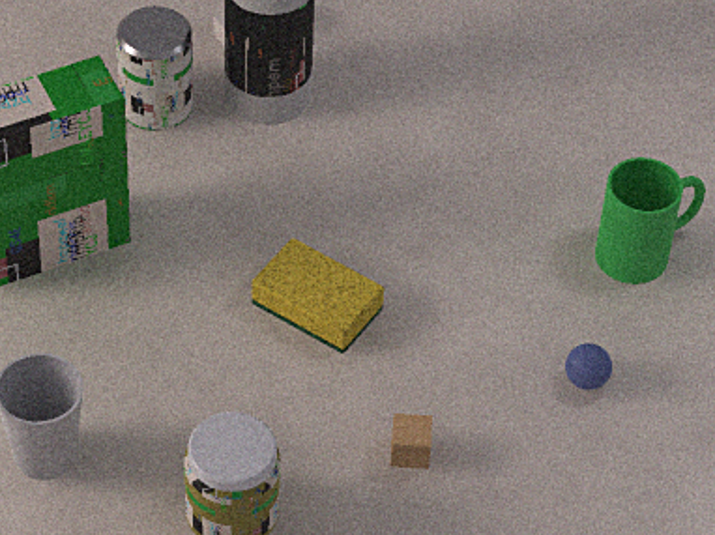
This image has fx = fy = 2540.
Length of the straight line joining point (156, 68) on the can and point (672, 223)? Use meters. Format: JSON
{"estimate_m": 0.52}
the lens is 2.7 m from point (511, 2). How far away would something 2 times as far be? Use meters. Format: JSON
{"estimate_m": 5.4}
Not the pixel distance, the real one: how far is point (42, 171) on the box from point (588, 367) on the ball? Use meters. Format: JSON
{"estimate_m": 0.53}
